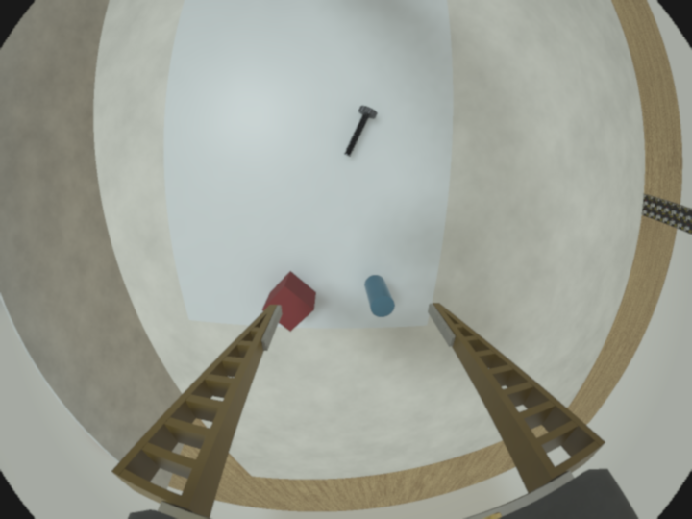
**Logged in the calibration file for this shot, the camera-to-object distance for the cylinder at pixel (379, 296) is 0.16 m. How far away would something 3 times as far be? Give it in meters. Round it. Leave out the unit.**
0.48

